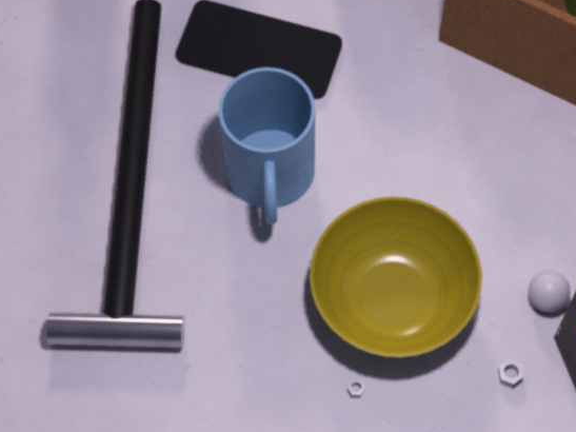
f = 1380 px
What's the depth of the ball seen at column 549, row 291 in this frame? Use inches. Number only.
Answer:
45
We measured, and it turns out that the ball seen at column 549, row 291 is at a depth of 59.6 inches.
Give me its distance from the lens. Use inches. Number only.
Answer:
59.6
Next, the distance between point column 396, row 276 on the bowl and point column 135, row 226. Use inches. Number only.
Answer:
11.9
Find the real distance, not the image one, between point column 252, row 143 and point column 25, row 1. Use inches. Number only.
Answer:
13.7
